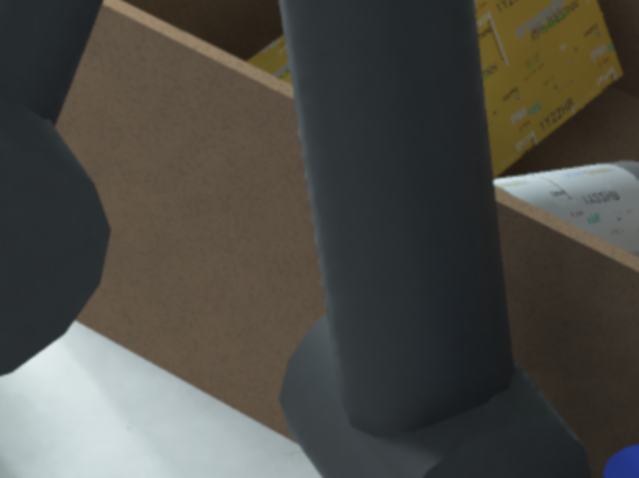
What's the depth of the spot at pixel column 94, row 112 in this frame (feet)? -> 4.8
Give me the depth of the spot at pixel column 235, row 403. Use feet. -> 4.9
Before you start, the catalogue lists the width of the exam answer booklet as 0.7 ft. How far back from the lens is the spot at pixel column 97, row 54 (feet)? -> 4.7
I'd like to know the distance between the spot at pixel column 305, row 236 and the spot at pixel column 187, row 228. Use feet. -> 0.2
